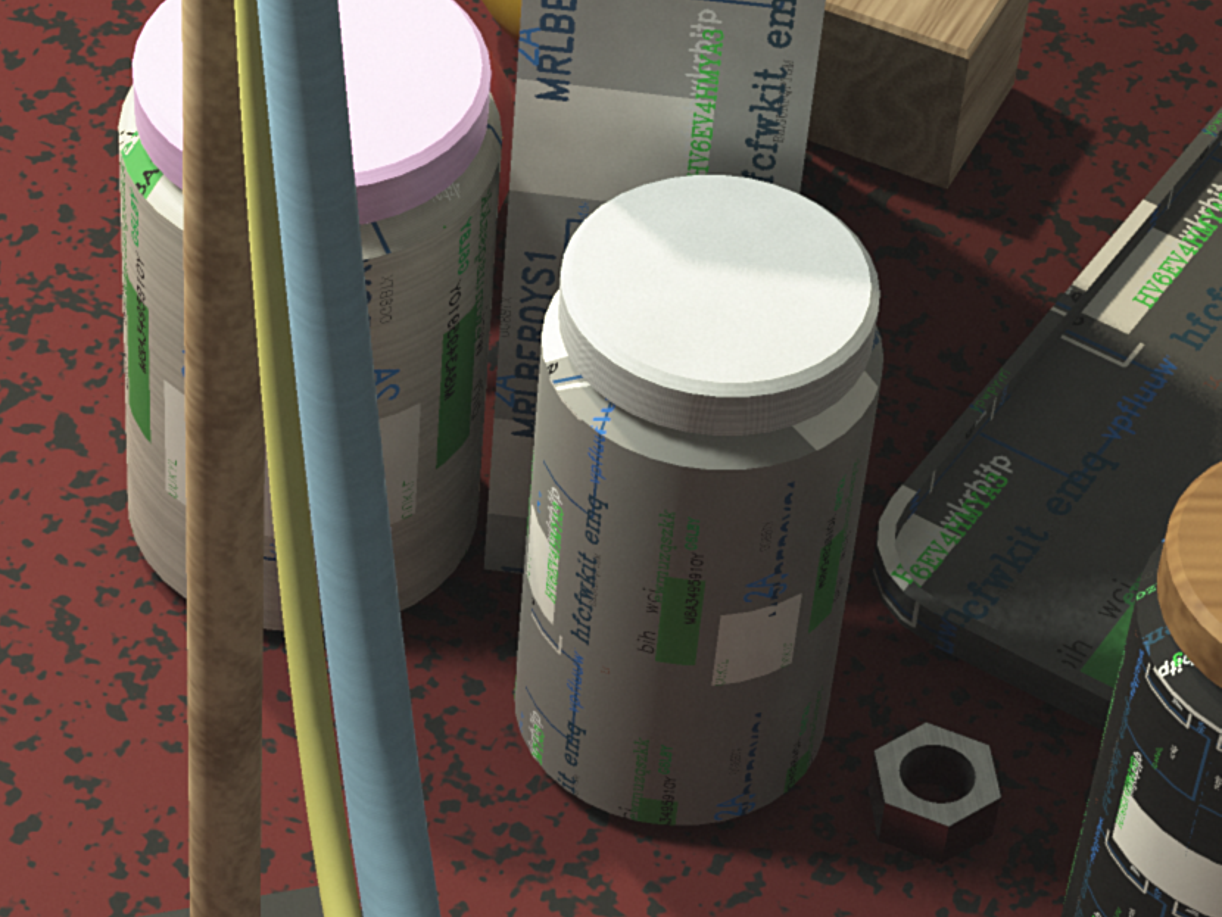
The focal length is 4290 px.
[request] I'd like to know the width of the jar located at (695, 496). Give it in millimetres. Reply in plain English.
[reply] About 68 mm.
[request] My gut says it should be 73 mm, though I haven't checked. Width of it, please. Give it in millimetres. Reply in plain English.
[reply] Approximately 68 mm.
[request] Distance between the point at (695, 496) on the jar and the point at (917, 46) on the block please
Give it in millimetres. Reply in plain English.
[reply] They're about 240 mm apart.
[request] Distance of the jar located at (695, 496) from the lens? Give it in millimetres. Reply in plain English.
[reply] Its depth is about 866 mm.
